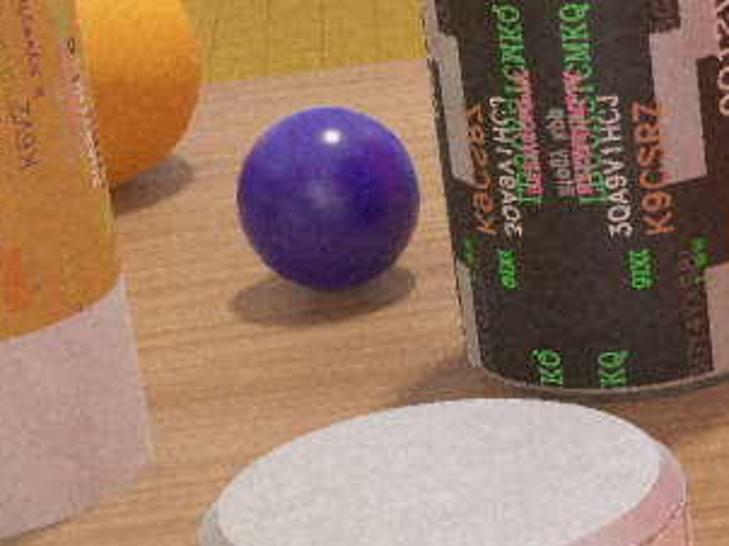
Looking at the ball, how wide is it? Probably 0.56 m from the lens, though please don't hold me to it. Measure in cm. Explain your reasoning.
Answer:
Distance from the camera ≈ 75.5 cm
Opposite edges: (237, 198), (418, 198)
Span in pixels = 418 - 237 = 181 px
Focal length ≈ 3280 px
Real span = distance from the camera · span in pixels / focal length = 75.5 · 181 / 3280 = 4.2 cm
